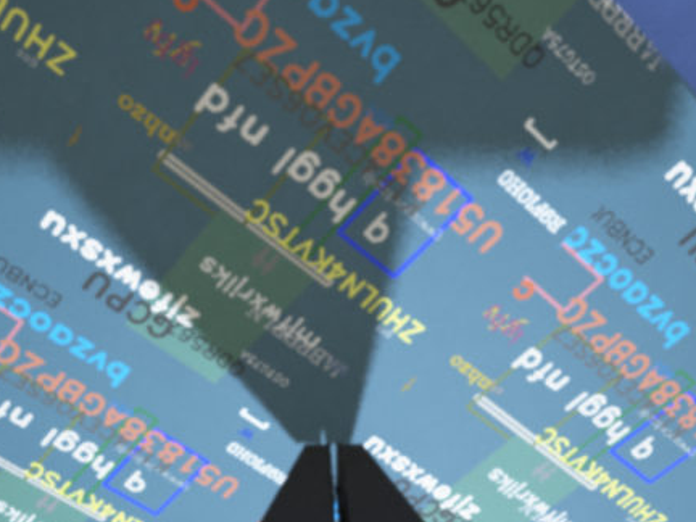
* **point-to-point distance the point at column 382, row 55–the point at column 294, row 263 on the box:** 3.8 centimetres
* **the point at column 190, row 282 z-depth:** 12.3 centimetres
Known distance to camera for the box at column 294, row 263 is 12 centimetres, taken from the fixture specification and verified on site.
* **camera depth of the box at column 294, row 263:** 12 centimetres
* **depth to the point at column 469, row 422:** 13.6 centimetres
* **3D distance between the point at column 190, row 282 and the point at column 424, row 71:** 5.3 centimetres
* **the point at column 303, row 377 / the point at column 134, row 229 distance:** 4.2 centimetres
